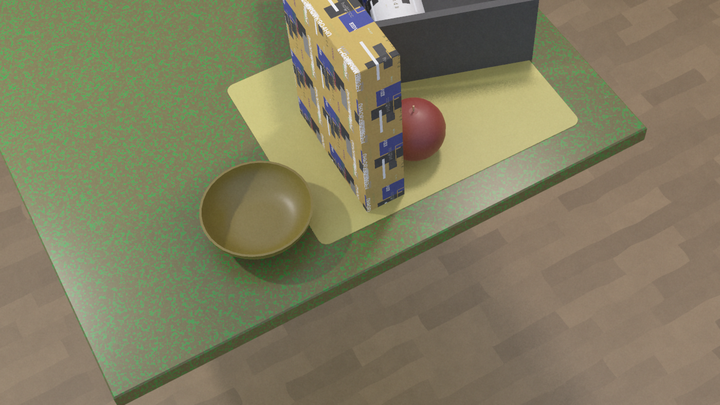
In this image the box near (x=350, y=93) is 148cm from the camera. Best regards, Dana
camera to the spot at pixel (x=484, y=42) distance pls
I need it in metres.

1.78 meters

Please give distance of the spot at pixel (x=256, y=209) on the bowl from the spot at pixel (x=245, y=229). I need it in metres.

0.04 meters

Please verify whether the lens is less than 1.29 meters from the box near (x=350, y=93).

nope

